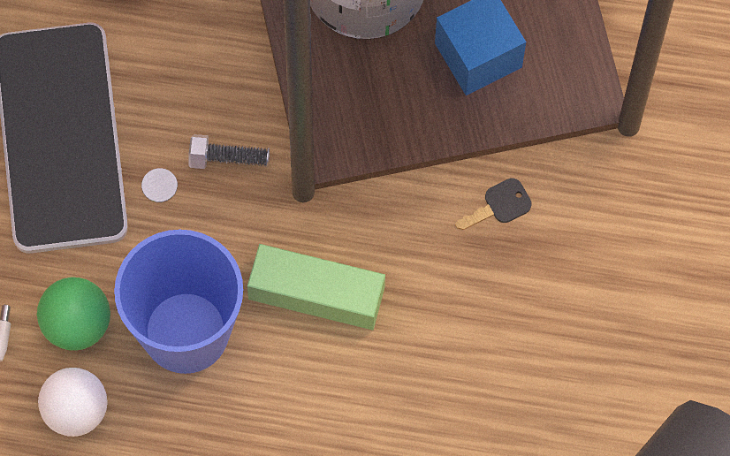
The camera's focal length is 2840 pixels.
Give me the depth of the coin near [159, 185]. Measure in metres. Approximately 1.71 metres.
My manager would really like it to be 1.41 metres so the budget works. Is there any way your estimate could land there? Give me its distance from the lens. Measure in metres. It's about 1.71 metres away.
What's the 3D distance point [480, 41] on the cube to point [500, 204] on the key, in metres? About 0.1 metres.
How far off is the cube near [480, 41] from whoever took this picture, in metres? 1.69 metres.
